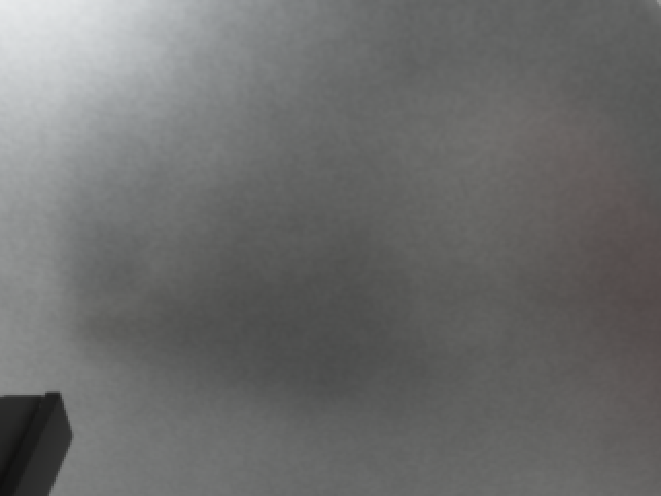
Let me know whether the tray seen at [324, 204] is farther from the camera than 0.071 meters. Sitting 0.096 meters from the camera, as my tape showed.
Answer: Yes.
